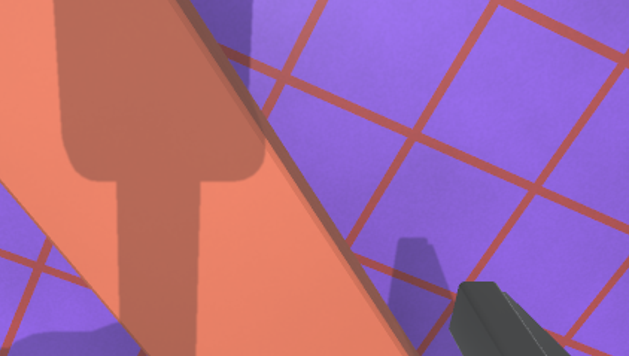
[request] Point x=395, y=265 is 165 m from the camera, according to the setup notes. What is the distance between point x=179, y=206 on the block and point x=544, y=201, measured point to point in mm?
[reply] 90 millimeters
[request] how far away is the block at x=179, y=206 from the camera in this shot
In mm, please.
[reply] 117 millimeters
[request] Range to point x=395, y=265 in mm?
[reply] Roughly 165 millimeters. The 165 m figure must have the wrong number or unit.
